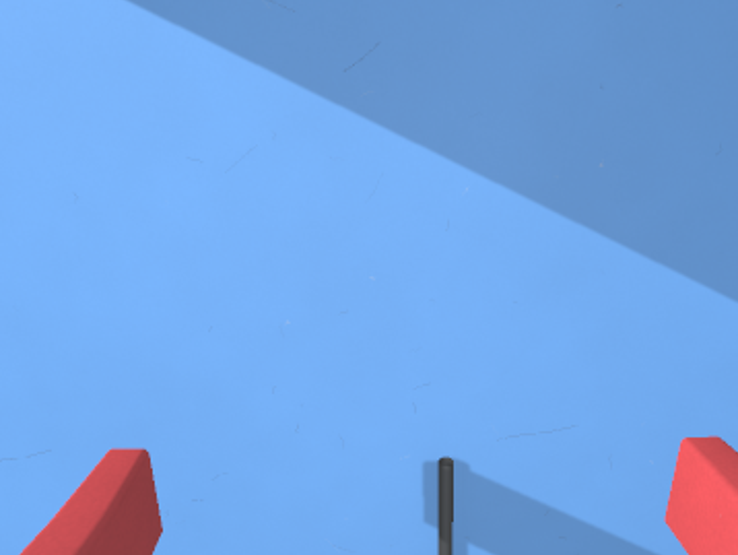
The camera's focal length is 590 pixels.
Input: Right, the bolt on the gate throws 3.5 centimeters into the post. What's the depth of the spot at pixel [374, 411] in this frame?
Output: around 16.2 centimeters
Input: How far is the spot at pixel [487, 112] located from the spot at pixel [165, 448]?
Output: around 12.7 centimeters
